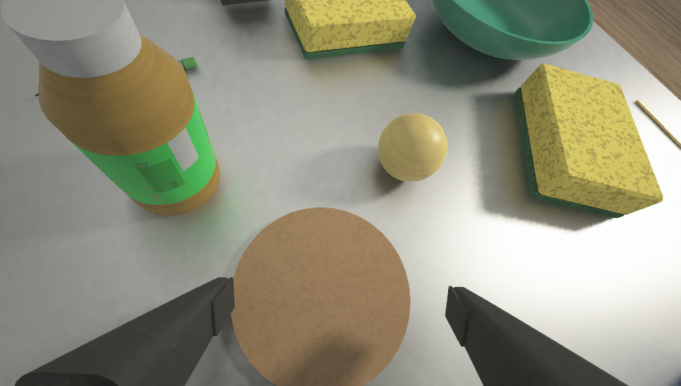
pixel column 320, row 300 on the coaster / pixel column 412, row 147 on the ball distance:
9.7 cm
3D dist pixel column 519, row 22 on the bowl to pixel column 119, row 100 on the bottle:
36.3 cm
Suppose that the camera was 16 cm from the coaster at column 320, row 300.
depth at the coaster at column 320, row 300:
16 cm
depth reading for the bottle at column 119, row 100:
10.2 cm
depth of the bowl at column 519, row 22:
31.4 cm
